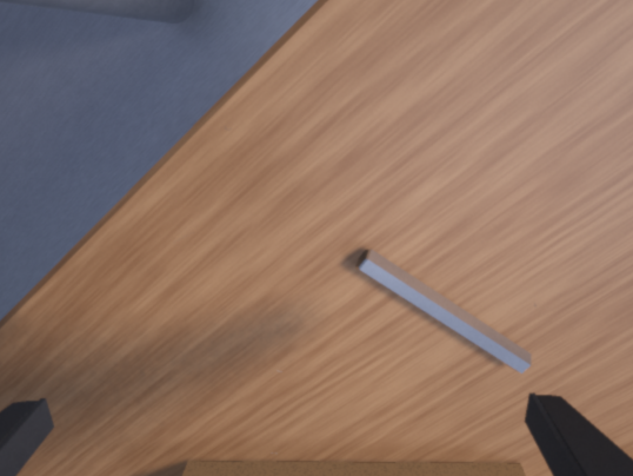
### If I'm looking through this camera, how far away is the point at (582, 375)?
148mm.

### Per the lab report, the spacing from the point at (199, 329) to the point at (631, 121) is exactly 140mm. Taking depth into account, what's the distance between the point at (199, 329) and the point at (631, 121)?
140mm.

